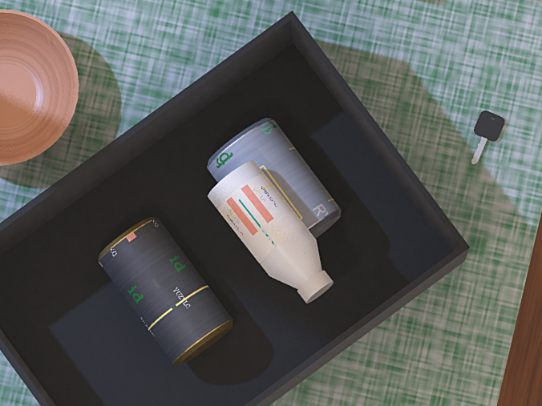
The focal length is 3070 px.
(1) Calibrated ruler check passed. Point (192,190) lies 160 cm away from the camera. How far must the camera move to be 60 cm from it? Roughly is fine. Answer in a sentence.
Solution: It works out to 100 cm.
